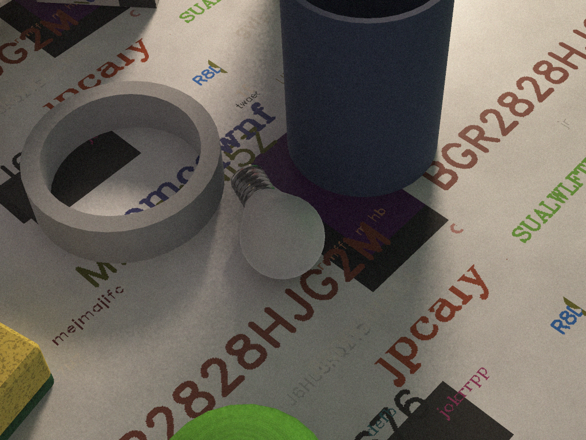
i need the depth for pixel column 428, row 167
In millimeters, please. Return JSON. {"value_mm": 502}
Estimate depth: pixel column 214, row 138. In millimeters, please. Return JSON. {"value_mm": 487}
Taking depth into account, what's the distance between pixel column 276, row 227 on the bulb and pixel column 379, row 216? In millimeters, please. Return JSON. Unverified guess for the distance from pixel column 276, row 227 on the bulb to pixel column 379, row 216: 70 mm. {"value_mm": 67}
